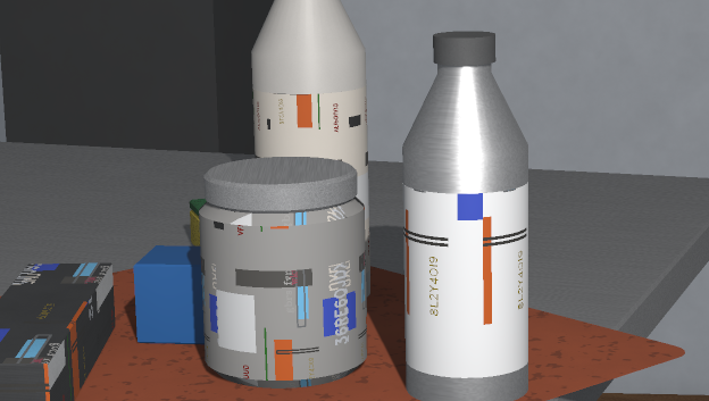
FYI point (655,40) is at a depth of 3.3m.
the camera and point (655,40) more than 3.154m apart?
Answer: Yes.
